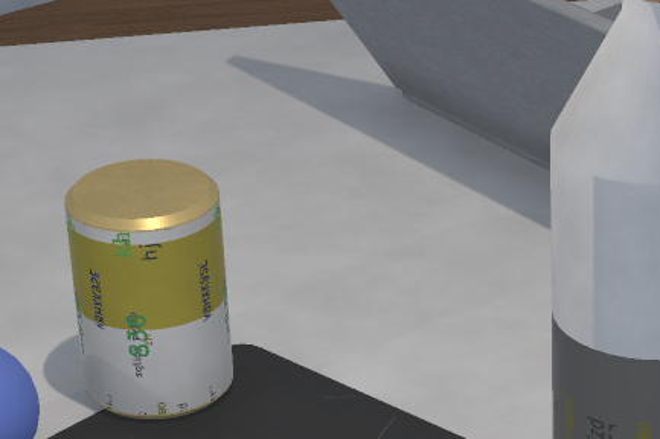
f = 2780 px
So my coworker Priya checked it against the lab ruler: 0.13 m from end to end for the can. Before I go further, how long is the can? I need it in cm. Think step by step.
Actual size = 13.0 cm (your figure)
There's nothing to calculate: the length is 13.0 cm.
